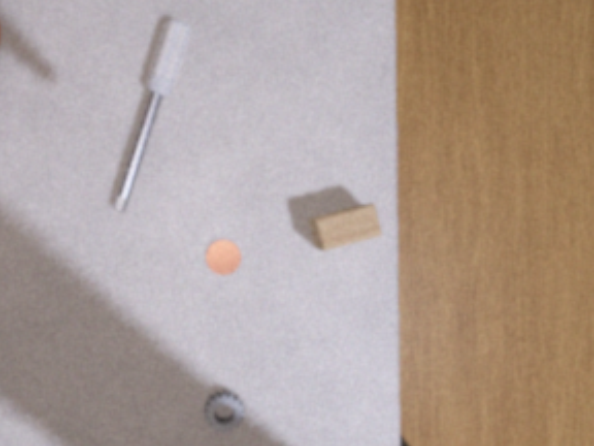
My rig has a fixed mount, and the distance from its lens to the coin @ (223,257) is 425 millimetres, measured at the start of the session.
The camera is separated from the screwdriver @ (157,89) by 399 millimetres.
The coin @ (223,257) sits 425 millimetres from the camera.
